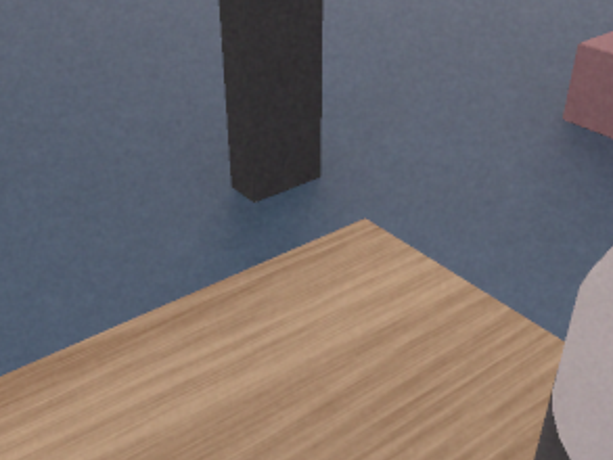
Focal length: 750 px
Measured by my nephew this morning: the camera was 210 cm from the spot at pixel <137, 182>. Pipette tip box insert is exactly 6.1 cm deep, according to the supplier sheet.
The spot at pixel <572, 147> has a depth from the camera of 226.4 cm.
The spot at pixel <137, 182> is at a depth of 210 cm.
